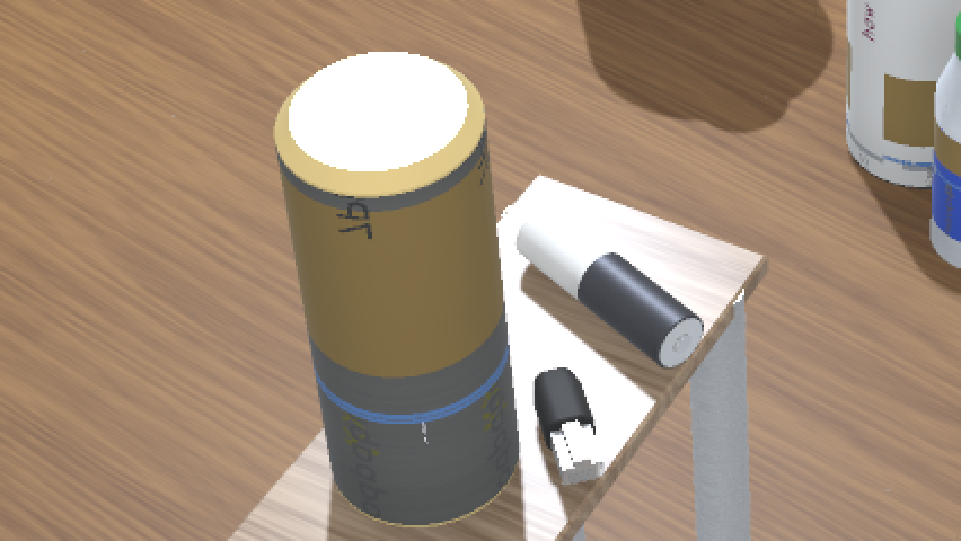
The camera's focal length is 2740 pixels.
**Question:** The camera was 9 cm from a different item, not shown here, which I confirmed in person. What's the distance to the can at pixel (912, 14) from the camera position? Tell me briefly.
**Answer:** 110.2 cm.

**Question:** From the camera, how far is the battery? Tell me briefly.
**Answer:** Depth: 80.2 cm.

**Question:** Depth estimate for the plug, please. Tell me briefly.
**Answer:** Estimated at 76.7 cm.

